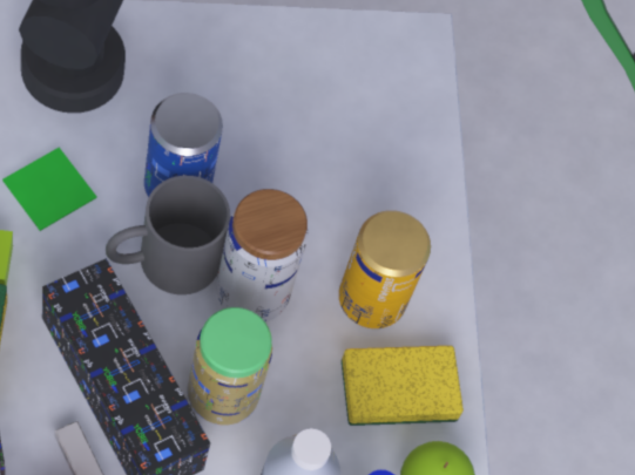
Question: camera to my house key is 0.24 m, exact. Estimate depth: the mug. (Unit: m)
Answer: 1.68 m from the camera.

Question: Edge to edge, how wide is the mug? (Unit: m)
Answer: About 0.08 m across.

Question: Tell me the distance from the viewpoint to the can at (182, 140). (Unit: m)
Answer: Roughly 1.59 m.

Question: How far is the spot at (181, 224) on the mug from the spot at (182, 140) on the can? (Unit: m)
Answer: It comes to 0.12 m.

